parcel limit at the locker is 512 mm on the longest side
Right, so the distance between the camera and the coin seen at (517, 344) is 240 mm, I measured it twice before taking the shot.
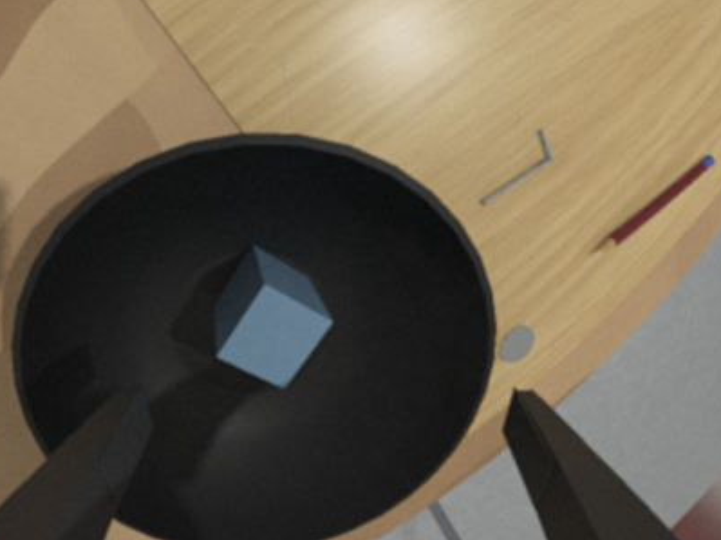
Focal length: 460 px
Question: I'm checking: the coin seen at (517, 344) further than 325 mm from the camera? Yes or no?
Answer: No.

